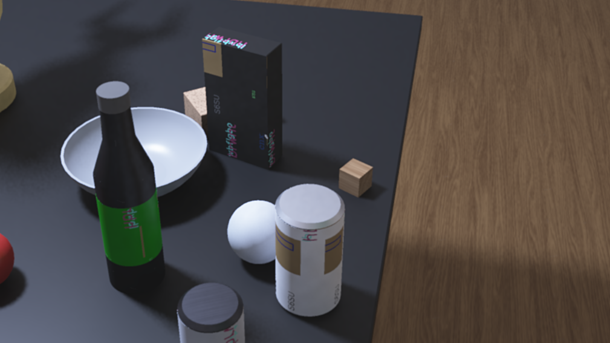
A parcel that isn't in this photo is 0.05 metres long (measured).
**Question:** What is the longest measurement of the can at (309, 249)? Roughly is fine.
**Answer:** 0.13 metres

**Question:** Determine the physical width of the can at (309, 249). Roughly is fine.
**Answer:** 0.06 metres

